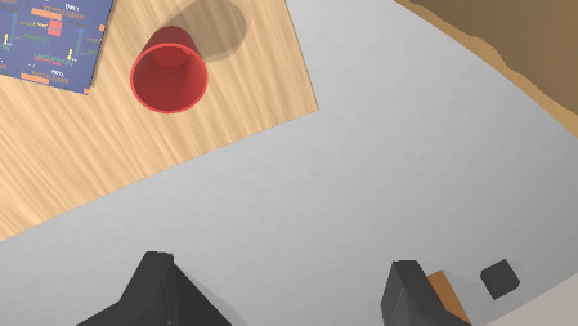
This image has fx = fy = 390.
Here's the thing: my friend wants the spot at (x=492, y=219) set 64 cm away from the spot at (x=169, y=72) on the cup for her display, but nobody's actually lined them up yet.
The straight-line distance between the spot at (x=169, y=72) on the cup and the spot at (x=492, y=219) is 254 cm.
